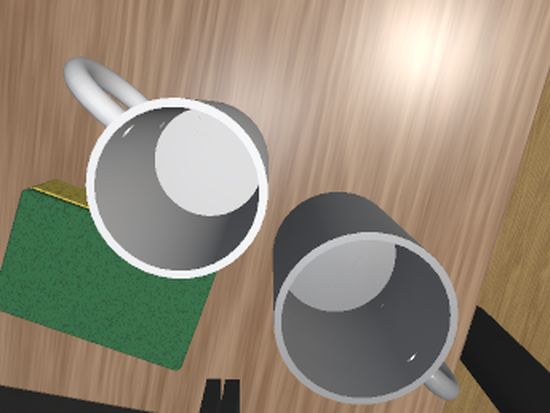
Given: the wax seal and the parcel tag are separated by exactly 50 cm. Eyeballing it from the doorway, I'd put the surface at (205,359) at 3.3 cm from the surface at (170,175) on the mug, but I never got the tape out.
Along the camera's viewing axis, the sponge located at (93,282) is 27.2 cm out.
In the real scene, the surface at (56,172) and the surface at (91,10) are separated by 8.8 cm, point to point.
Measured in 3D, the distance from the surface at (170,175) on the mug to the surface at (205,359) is 11.4 cm.
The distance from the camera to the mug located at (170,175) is 29.9 cm.
